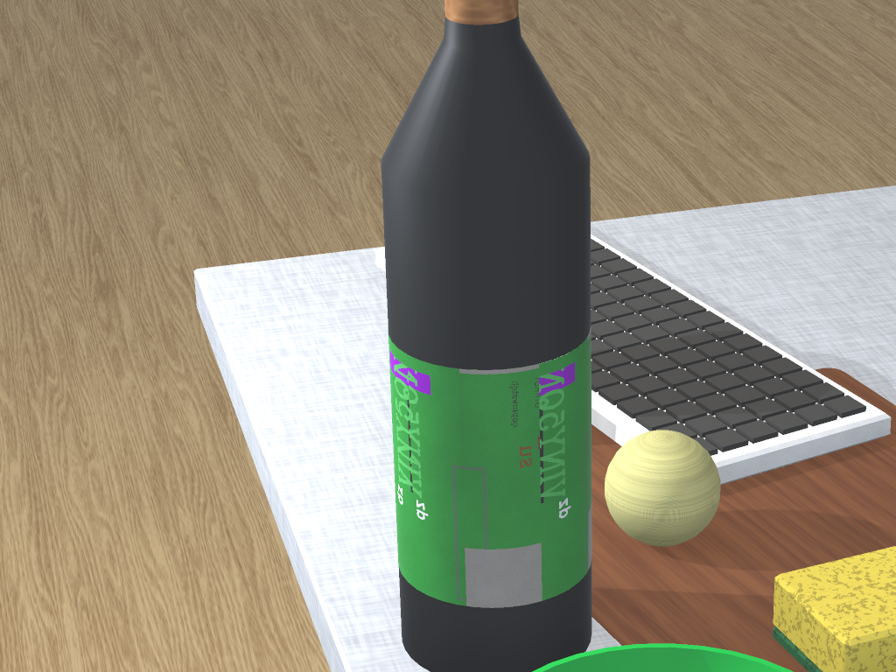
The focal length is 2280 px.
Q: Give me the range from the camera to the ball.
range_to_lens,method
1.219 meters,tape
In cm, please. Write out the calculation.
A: Depth ≈ 121.9 cm (from the question)
So the depth is 121.9 cm.
